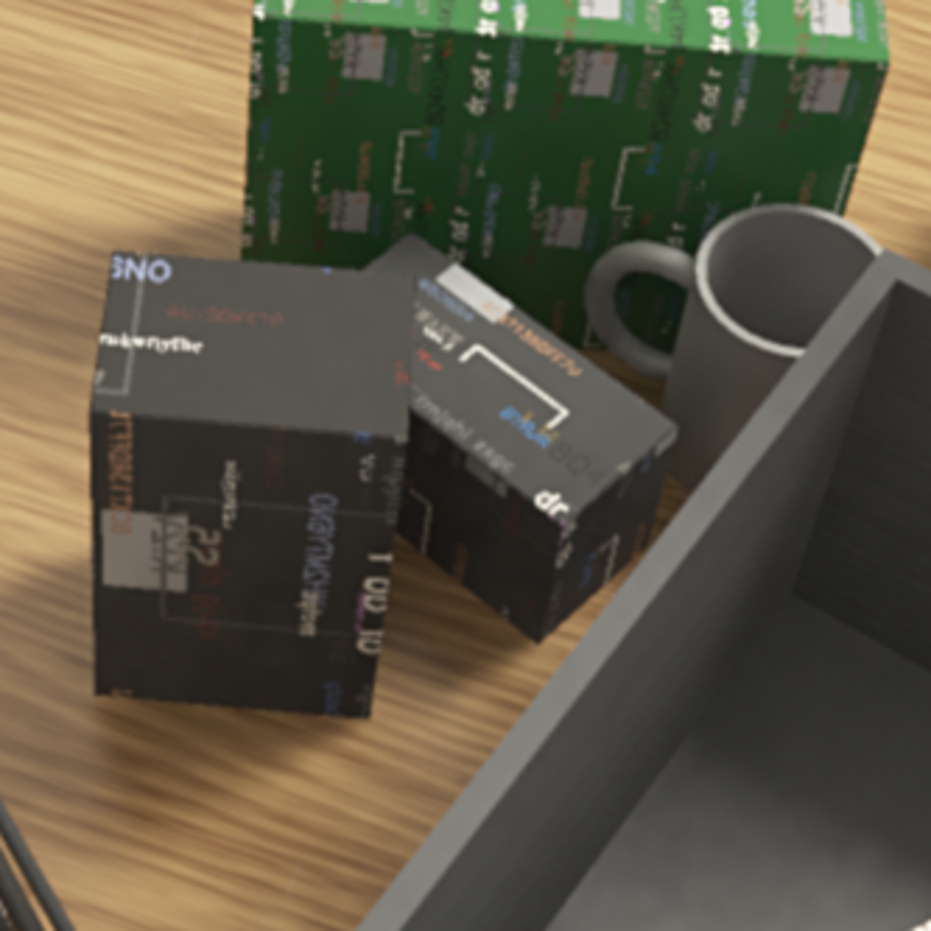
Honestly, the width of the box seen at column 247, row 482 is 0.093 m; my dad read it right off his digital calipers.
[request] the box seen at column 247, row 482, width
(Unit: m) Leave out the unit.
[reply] 0.093
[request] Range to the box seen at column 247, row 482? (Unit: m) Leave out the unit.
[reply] 0.828
